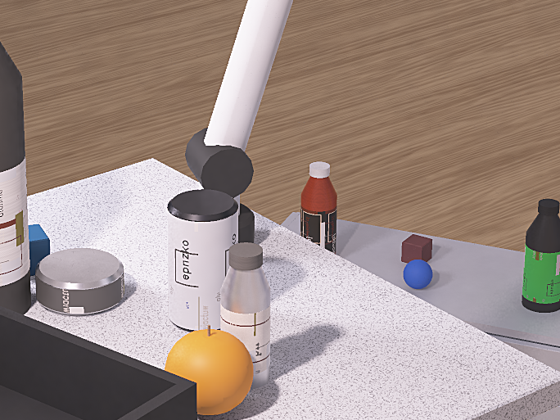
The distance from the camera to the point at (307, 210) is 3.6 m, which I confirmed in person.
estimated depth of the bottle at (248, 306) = 2.15 m.
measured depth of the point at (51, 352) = 2.12 m.
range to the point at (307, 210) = 3.6 m.
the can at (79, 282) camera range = 2.32 m.
